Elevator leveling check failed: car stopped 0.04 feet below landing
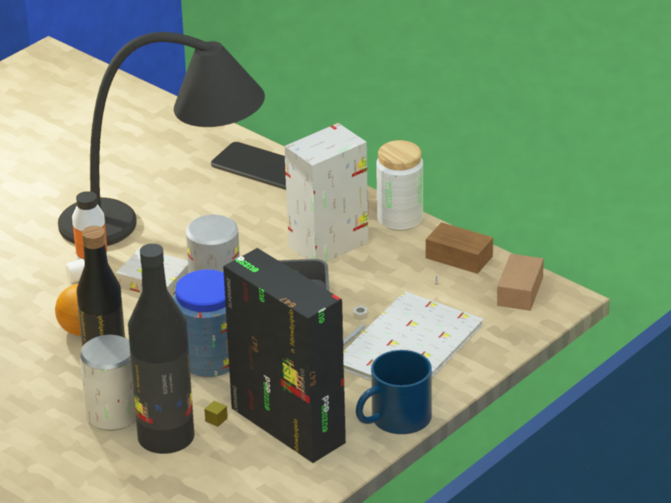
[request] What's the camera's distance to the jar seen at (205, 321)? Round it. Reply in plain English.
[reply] About 11 feet from the camera.
